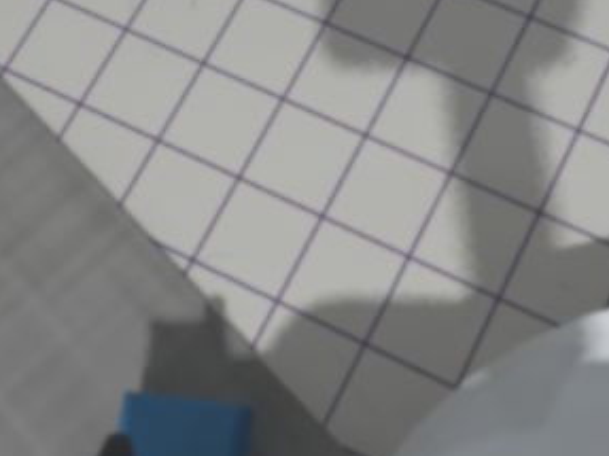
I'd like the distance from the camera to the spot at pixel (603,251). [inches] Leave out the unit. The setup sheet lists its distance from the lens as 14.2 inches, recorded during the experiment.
14.2
